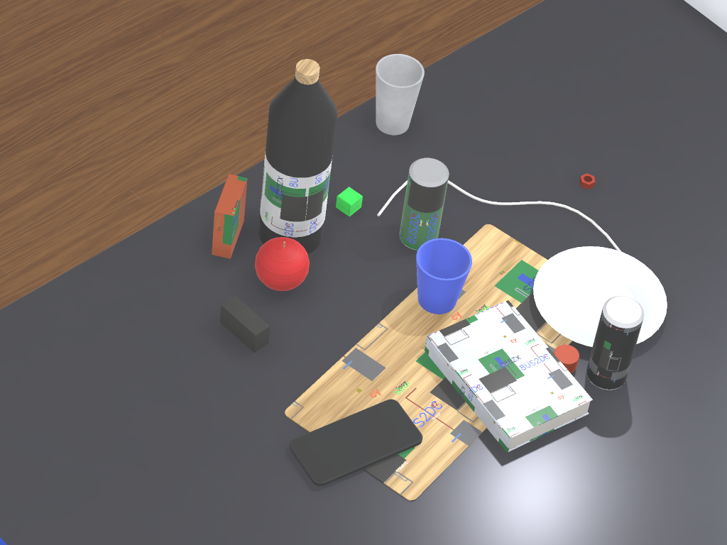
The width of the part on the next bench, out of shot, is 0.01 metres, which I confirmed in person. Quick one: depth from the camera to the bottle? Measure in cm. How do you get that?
True size ~ 8.5 cm
Edge pixels: (265, 151), (331, 159)
Apparent size = sqrt((331 - 265)**2 + (159 - 151)**2) = 66 px
Focal length ~ 2350 px
Depth = focal length * true size / apparent size = 2350 * 8.5 / 66 = 302.7 cm
